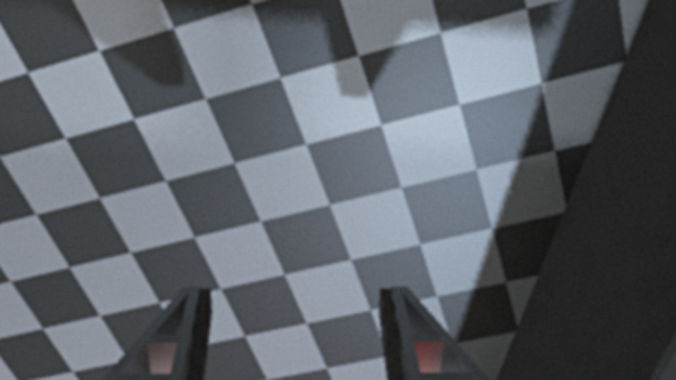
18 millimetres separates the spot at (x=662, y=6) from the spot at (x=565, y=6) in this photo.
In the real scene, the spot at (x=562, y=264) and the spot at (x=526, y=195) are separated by 18 millimetres, point to point.
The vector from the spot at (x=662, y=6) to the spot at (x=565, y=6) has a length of 18 millimetres.
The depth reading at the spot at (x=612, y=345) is 160 millimetres.
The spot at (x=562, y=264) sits 192 millimetres from the camera.
